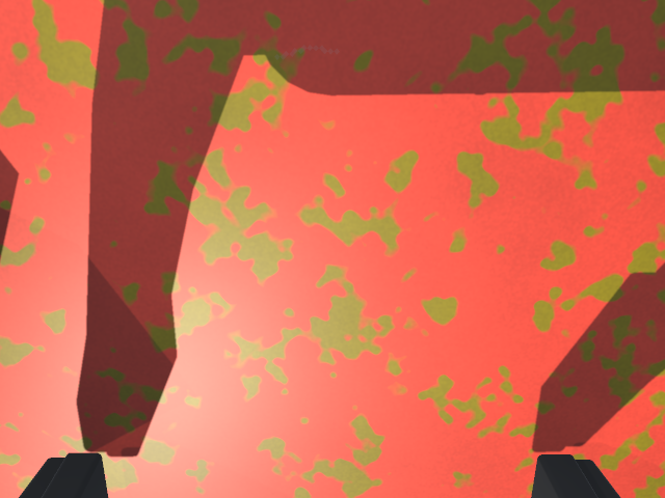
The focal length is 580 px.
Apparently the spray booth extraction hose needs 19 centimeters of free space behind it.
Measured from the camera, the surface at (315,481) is 12 centimeters away.
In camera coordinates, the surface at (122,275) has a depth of 10 centimeters.
